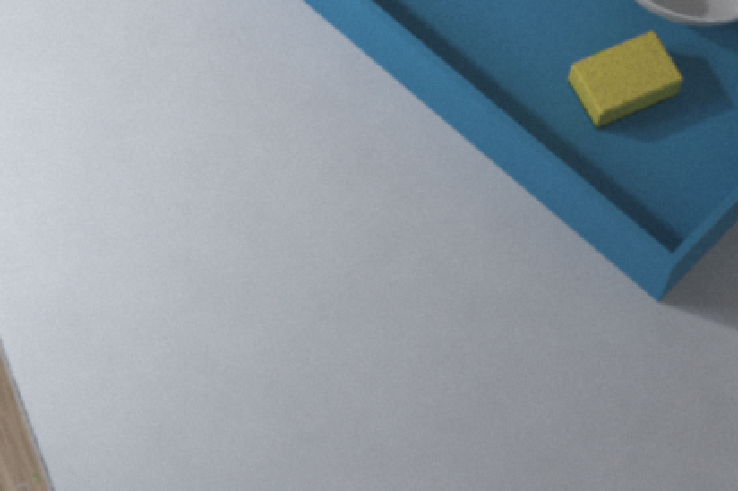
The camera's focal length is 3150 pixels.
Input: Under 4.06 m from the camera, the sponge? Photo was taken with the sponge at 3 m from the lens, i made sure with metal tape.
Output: Yep
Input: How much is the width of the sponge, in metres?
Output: Approximately 0.07 m
